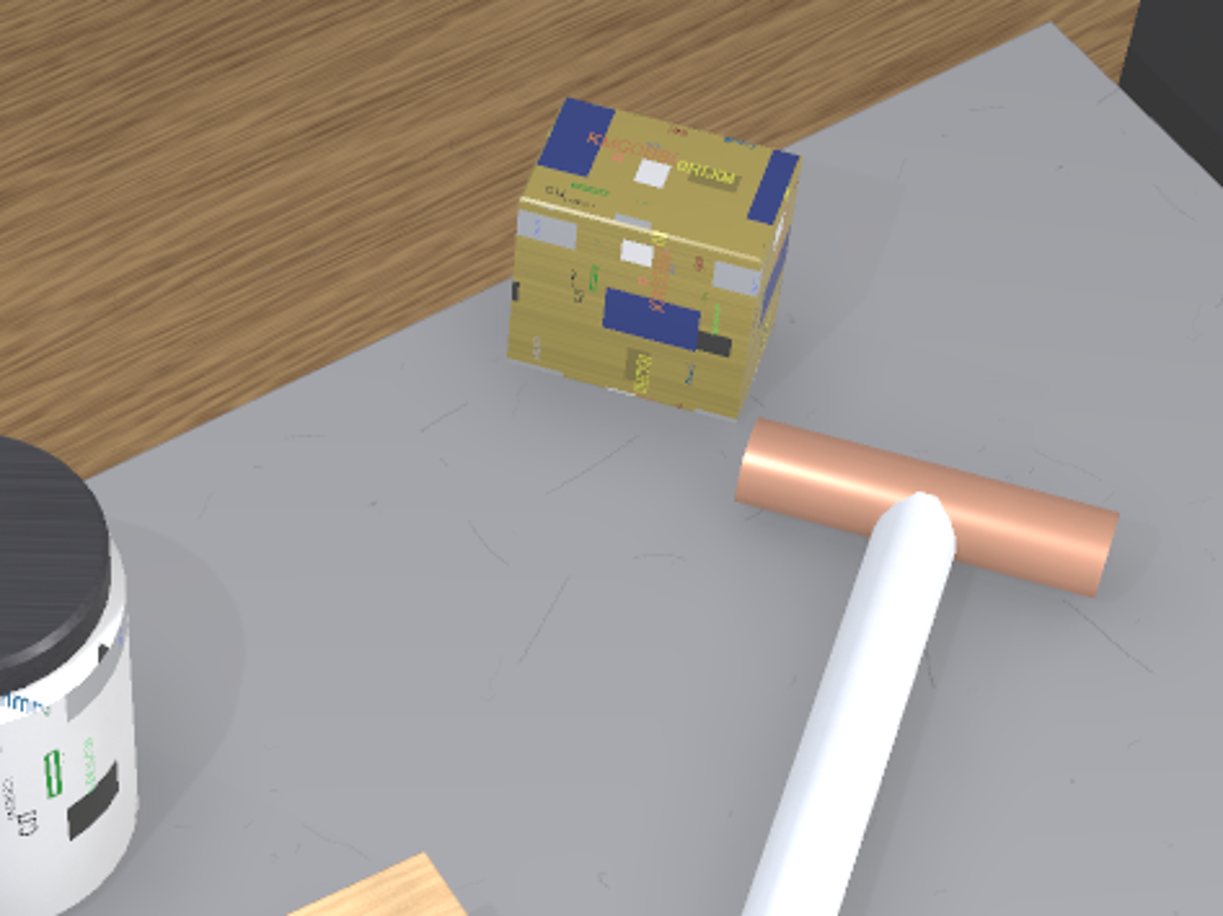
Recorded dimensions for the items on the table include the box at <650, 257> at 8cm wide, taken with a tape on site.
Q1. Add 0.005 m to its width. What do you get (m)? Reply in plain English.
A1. That would be 0.085 m.

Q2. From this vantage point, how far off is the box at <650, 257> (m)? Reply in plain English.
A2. It's 1.084 m away.

